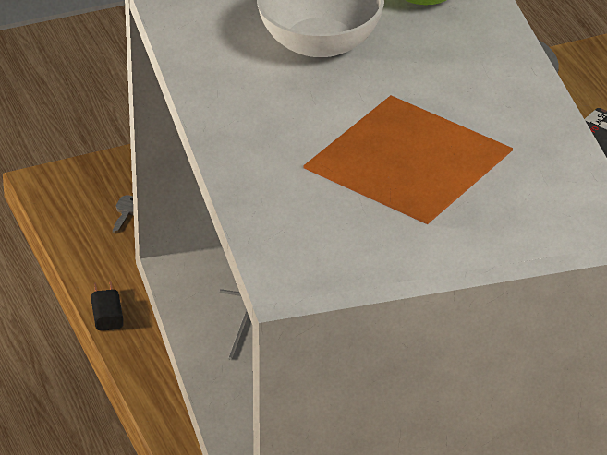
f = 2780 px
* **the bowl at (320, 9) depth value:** 211 centimeters
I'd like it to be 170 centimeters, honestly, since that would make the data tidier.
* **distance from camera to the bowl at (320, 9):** 211 centimeters
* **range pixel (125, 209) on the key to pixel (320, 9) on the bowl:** 36 centimeters
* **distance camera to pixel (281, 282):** 187 centimeters
